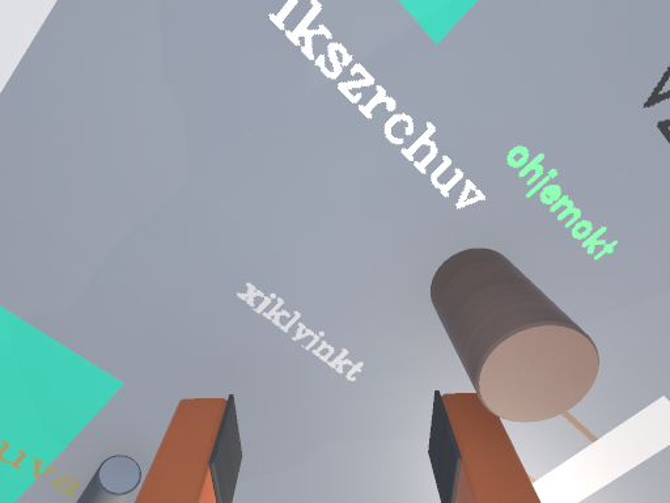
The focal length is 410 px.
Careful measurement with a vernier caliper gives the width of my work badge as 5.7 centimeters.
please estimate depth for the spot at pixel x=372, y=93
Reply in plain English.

It's about 10.3 centimeters away.

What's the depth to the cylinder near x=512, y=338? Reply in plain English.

It's roughly 8.2 centimeters from the lens.

